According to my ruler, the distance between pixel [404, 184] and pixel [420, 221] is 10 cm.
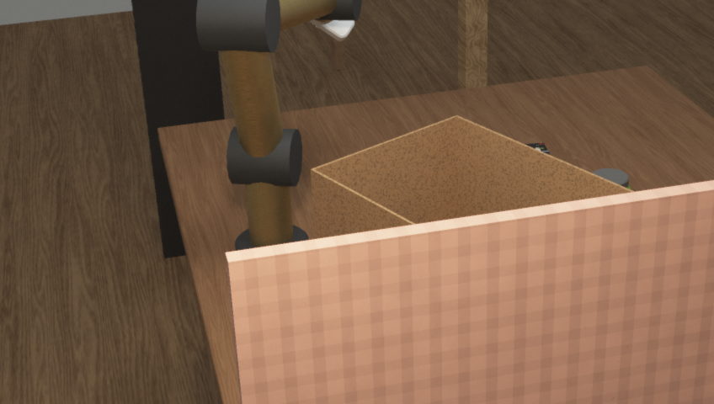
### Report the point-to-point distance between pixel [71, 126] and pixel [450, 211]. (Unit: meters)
approximately 3.64 m

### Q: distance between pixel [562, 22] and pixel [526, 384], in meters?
approximately 5.41 m

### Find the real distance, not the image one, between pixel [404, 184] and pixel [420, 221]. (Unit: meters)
0.1 m

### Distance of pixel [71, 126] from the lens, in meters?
approximately 5.74 m

